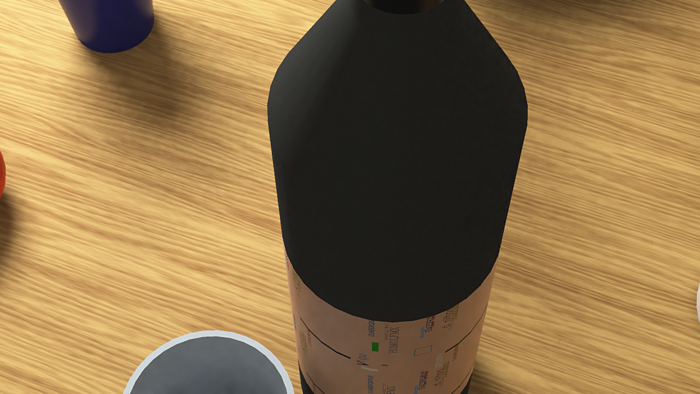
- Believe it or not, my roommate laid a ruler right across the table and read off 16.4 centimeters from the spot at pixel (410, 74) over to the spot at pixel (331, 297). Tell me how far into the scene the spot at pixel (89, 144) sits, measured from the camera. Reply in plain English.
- Seen from the camera, the spot at pixel (89, 144) lies at a depth of 89.3 centimeters.
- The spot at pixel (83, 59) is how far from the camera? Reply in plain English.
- Seen from the camera, the spot at pixel (83, 59) lies at a depth of 94.1 centimeters.
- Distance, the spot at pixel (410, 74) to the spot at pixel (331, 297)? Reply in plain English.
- The spot at pixel (410, 74) and the spot at pixel (331, 297) are 16.4 centimeters apart.
